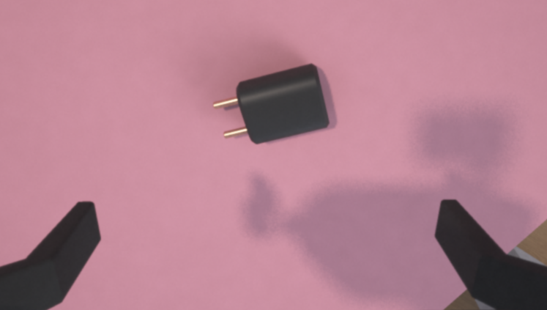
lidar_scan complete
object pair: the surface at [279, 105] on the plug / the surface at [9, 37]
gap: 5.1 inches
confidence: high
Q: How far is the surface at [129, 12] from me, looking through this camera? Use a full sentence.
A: The z-distance from the camera to the surface at [129, 12] is 7.8 inches.
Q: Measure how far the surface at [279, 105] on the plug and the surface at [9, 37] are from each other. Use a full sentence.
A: The straight-line distance between the surface at [279, 105] on the plug and the surface at [9, 37] is 5.1 inches.
